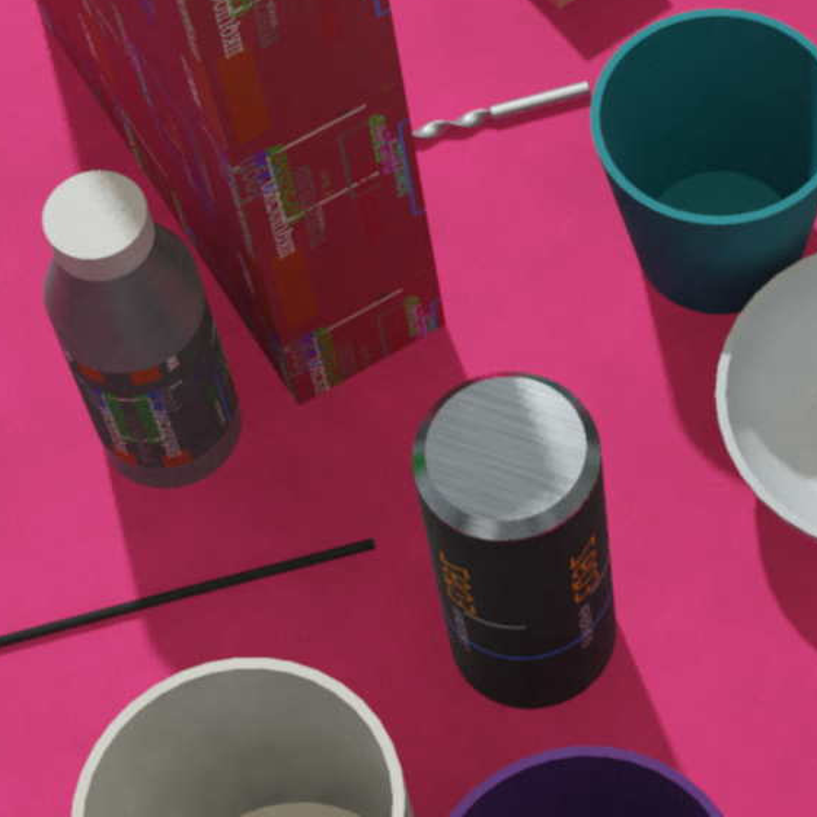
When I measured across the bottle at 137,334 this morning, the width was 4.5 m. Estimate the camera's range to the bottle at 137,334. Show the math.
4.5 m can't be right, so I'll go by the picture.
Real size ≈ 4.5 cm
Edge pixels: (63, 353), (208, 304)
Size in the image = sqrt((208 - 63)^2 + (353 - 304)^2) = 153 px
Focal length ≈ 2930 px
Distance from the camera = focal length * real size / size in the image = 2930 * 4.5 / 153 = 86.2 cm
